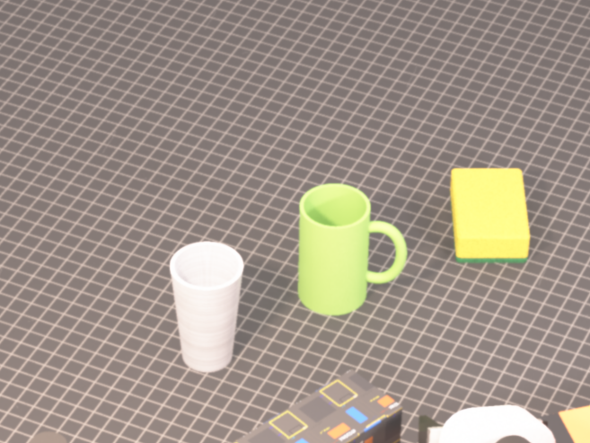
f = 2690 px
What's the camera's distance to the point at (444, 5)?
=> Approximately 9.7 feet
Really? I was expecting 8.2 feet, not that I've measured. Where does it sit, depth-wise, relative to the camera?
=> Approximately 9.7 feet
